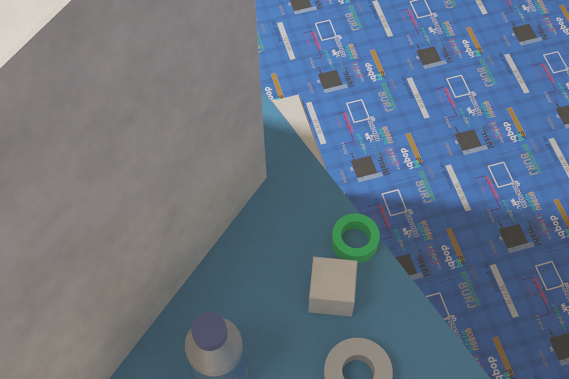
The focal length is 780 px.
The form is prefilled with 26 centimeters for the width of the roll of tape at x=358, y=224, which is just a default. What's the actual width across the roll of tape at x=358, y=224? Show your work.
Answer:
Depth: about 82.6 cm
Edges: (332, 232), (378, 243)
Span in pixels = sqrt((378 - 332)^2 + (243 - 232)^2) = 47 px
Real span = depth * span in pixels / focal length = 82.6 * 47 / 780 = 5.0 cm
